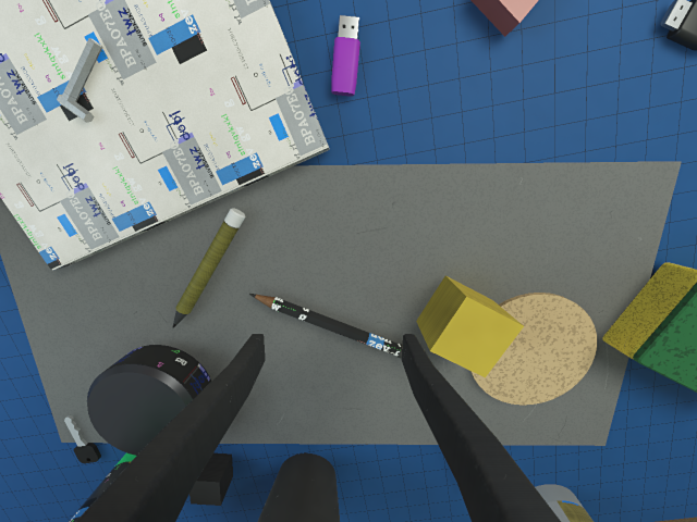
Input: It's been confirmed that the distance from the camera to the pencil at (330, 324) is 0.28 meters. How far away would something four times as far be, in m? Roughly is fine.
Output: That would be 1.12 meters.
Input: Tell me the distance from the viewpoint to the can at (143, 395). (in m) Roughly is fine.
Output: It's 0.27 meters away.
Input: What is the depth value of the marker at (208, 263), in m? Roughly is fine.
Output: 0.26 meters from the camera.
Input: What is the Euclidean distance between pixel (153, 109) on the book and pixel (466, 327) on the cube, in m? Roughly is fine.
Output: Straight line: 0.3 meters.
